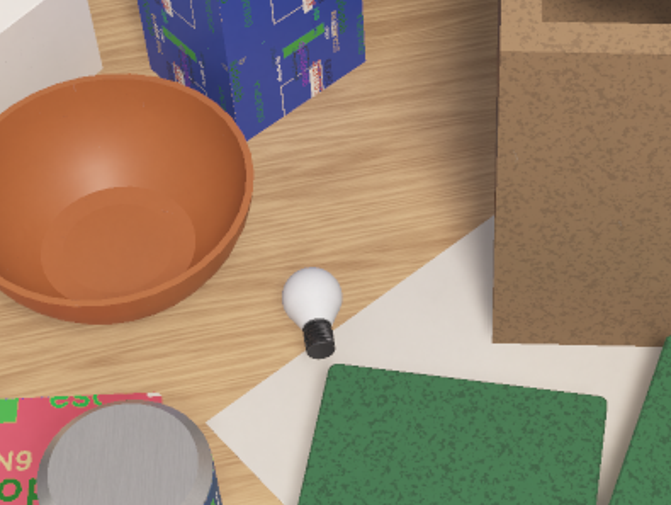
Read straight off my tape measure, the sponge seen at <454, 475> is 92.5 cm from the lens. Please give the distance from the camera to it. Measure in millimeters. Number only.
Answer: 925
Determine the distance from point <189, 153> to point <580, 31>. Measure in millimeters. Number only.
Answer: 319
